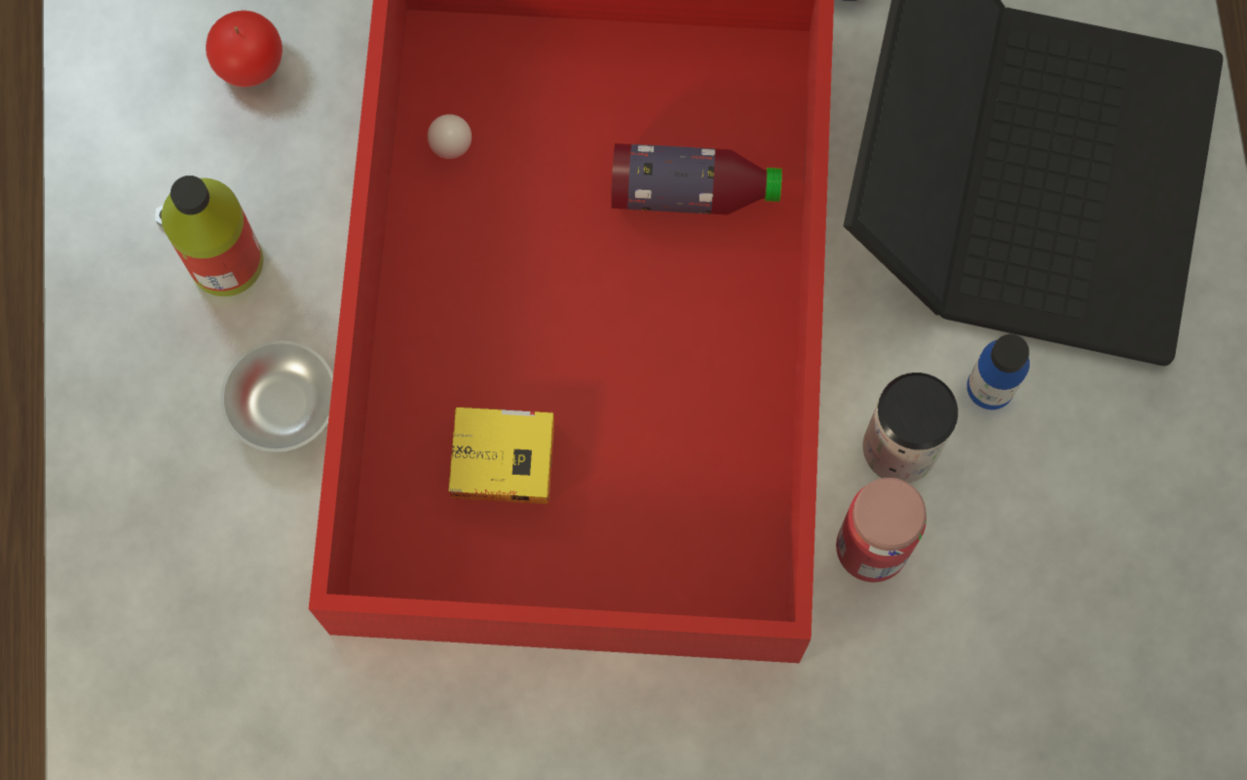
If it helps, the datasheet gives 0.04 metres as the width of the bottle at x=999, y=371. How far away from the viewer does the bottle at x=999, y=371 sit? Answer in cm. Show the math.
True size: about 4.0 cm (as stated)
Endpoints: (978, 359), (1020, 384)
Size in pixels = sqrt((1020 - 978)^2 + (384 - 359)^2) = 49 px
Focal length: about 2070 px
Depth = focal length * true size / size in pixels = 2070 * 4.0 / 49 = 169.0 cm
